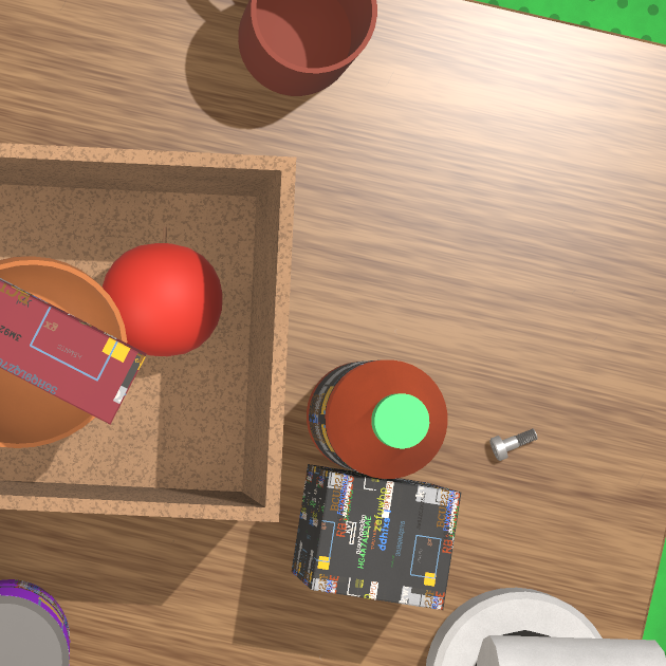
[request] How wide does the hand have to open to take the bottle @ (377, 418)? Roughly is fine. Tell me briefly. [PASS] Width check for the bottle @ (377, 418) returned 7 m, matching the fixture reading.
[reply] Roughly 7 cm. The 7 m figure must have the wrong number or unit.
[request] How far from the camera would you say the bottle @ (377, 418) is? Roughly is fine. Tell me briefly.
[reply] Estimated at 117 cm.
